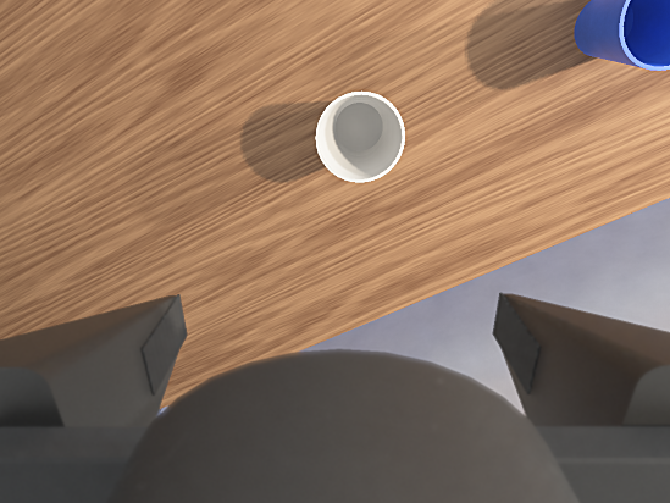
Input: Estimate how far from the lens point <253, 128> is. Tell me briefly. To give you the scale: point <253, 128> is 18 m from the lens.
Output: Roughly 18.1 inches. The 18 m figure must have the wrong number or unit.
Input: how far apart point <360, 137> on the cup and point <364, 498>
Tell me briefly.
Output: I'd say 17.7 inches.
